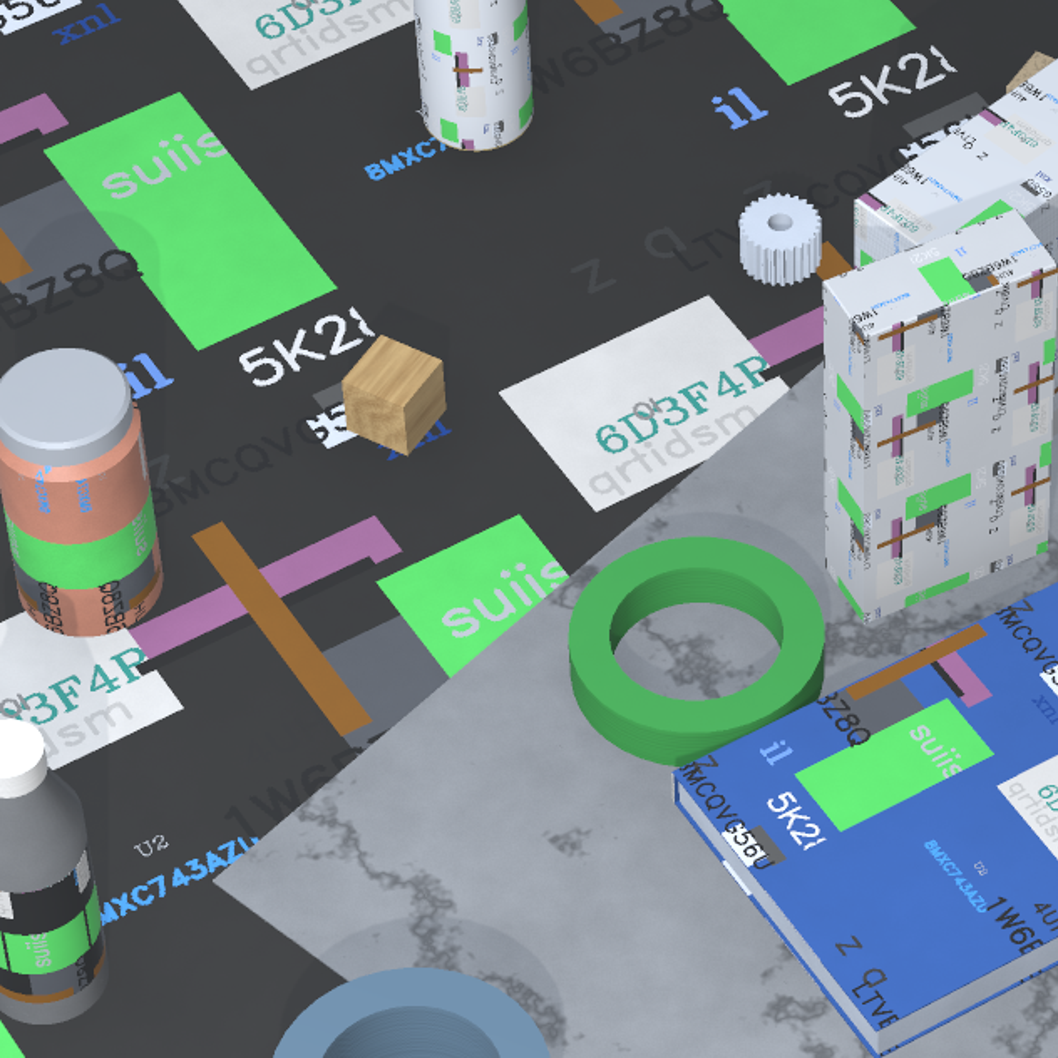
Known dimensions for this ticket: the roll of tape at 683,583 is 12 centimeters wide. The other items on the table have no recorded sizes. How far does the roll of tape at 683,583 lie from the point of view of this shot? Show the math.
Real size = 12.0 cm (given)
Edge pixels: (576, 698), (808, 584)
Size in pixels = sqrt((808 - 576)^2 + (698 - 584)^2) = 258 px
Focal length ≈ 5520 px
Distance = focal length * real size / size in pixels = 5520 * 12.0 / 258 = 256.7 cm
